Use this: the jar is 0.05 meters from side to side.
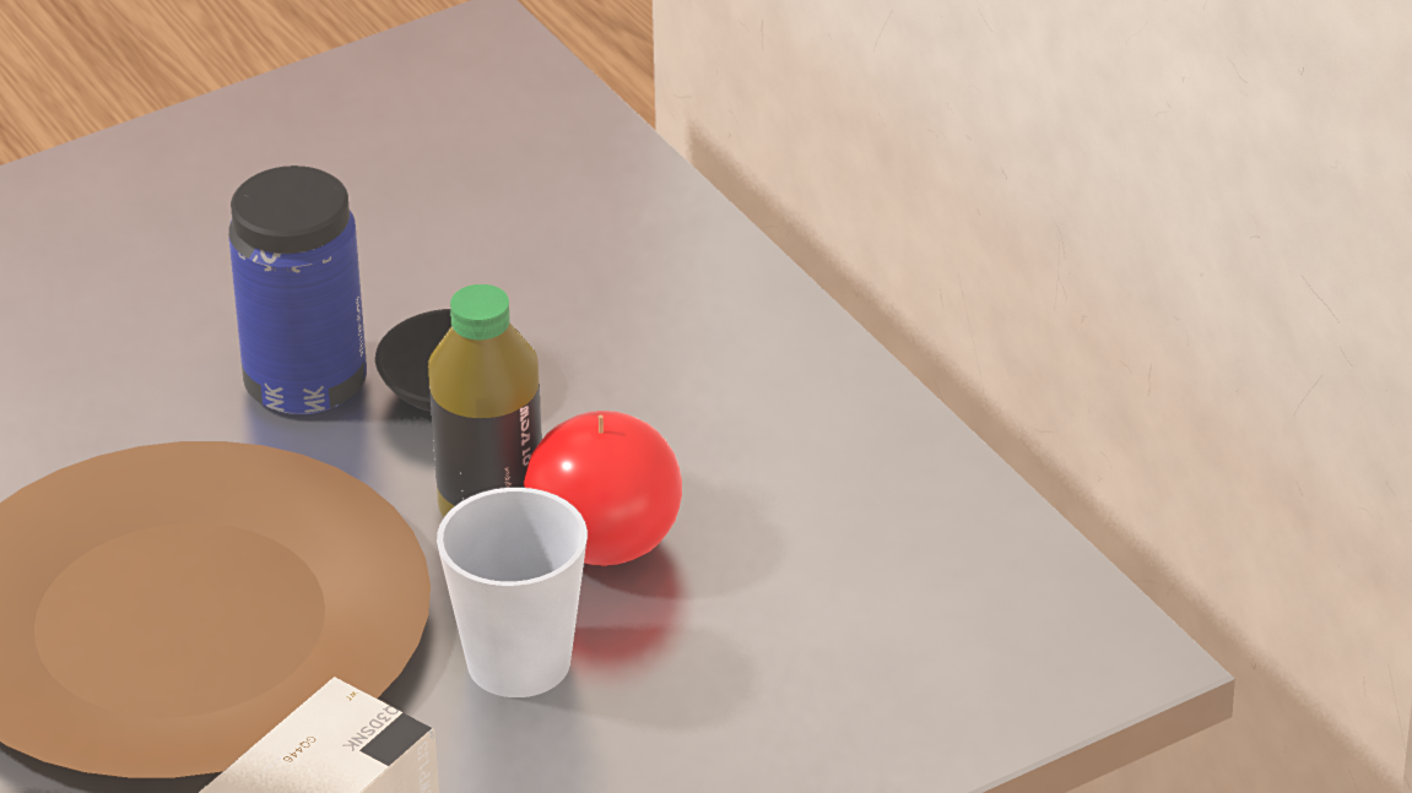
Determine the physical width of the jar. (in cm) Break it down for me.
Actual size = 5.0 cm (as stated)
So the width is 5.0 cm.
